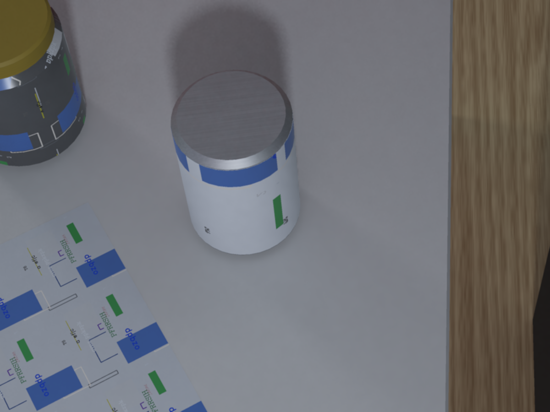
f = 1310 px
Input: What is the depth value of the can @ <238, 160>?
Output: 30.4 inches
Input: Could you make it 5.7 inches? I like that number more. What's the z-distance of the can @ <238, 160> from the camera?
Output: 30.4 inches
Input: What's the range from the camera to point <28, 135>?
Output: 34.5 inches
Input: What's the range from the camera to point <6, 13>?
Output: 33 inches
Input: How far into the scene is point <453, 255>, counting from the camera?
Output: 64.4 inches
